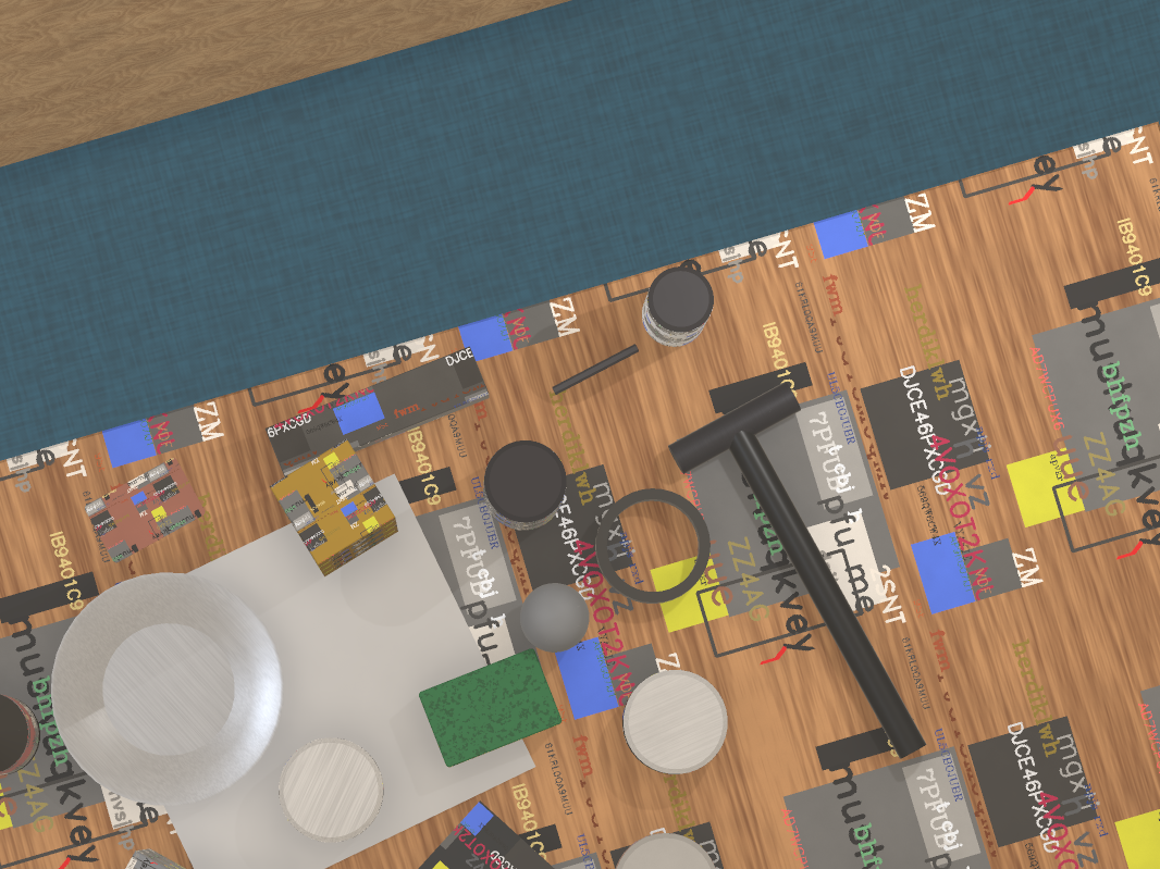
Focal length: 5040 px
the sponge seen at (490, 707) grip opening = 7 centimeters
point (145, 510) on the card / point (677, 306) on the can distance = 48 centimeters
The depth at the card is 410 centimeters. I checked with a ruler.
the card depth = 410 centimeters
